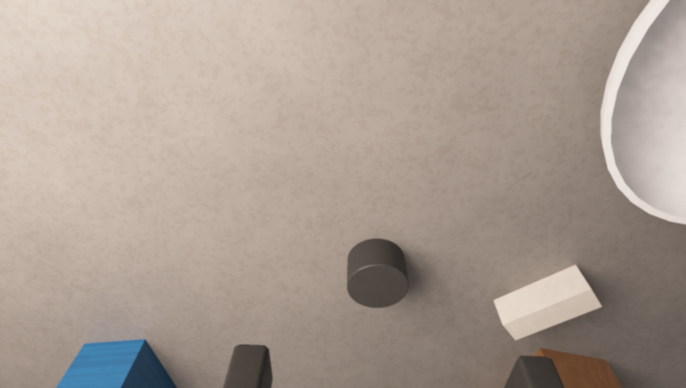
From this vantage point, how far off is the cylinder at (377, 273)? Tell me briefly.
The cylinder at (377, 273) is at a depth of 22.4 cm.
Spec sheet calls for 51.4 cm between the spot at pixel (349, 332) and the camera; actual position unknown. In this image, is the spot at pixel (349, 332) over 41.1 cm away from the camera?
No.
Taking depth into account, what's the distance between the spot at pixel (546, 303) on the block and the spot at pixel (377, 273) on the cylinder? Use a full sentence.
Taking depth into account, the spot at pixel (546, 303) on the block and the spot at pixel (377, 273) on the cylinder are 10.6 cm apart.
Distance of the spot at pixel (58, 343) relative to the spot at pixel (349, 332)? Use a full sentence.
The straight-line distance between the spot at pixel (349, 332) and the spot at pixel (58, 343) is 22 cm.
